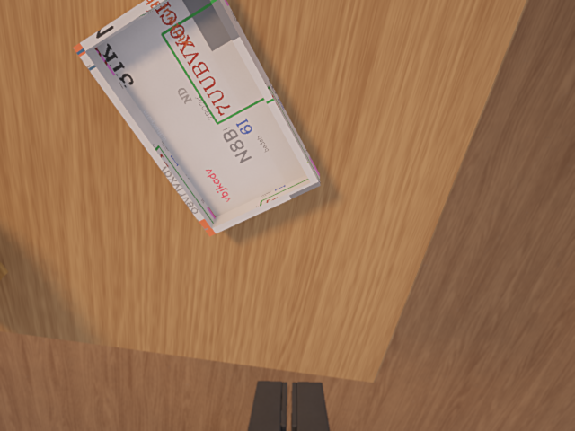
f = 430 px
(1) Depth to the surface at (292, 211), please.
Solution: 0.276 meters
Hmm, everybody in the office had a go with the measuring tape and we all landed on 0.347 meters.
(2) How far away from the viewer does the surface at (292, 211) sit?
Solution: 0.347 meters
